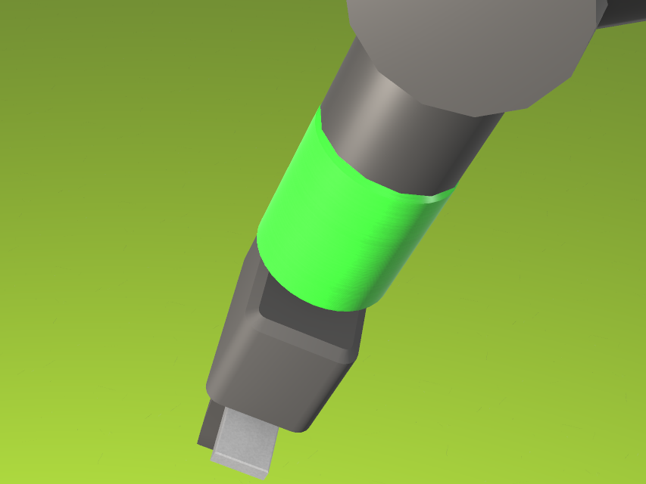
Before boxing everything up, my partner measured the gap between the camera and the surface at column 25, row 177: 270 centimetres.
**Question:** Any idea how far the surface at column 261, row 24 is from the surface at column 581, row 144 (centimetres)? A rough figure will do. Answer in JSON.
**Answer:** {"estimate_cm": 115}

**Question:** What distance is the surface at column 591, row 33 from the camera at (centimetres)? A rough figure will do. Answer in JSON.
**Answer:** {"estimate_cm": 32}

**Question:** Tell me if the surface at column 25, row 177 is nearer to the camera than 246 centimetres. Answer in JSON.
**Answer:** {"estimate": false}

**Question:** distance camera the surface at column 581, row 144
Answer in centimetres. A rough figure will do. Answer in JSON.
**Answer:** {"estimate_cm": 296}

